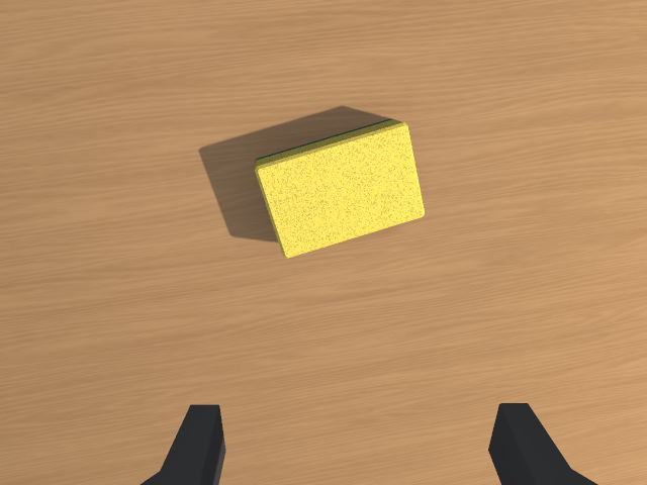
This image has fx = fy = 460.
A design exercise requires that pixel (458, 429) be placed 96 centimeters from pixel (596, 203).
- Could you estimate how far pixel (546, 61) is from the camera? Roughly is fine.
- 34 centimeters
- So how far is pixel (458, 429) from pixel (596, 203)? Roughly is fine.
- 25 centimeters
